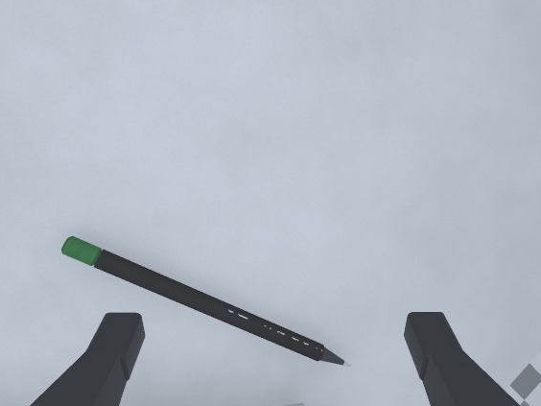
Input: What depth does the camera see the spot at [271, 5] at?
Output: about 0.163 metres
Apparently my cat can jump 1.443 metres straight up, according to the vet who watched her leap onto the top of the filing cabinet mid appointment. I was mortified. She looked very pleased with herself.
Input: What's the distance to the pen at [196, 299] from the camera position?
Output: about 0.164 metres
